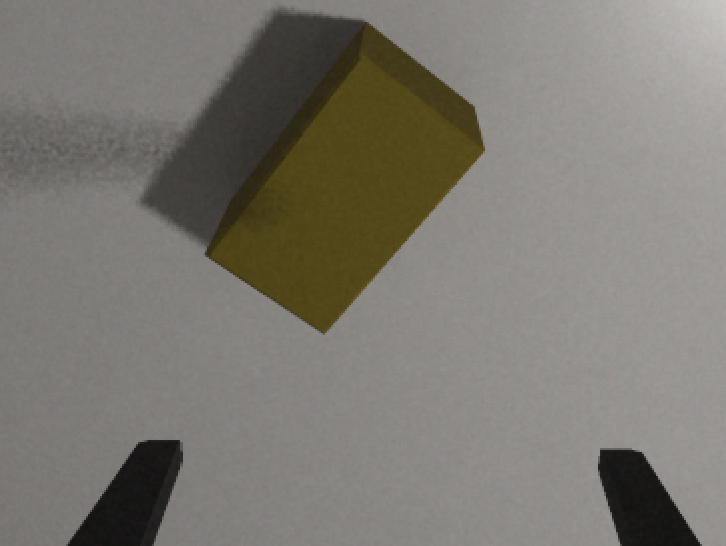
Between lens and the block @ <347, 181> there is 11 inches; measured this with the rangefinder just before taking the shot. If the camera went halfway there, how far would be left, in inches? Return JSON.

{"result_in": 5.5}

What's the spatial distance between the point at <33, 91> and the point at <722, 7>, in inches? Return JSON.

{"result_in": 9.9}

